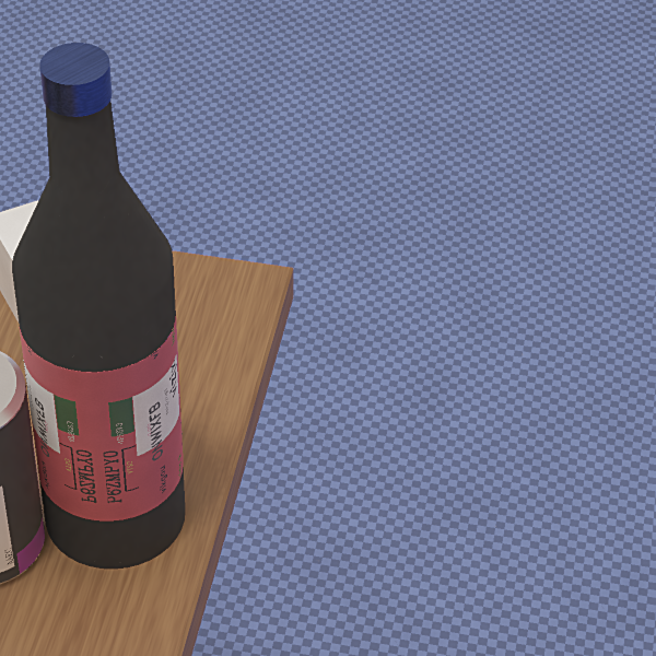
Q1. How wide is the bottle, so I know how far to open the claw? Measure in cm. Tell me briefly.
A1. Approximately 7.4 centimetres.

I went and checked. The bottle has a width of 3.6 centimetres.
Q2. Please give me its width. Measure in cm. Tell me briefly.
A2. You said it's 3.6 centimetres.

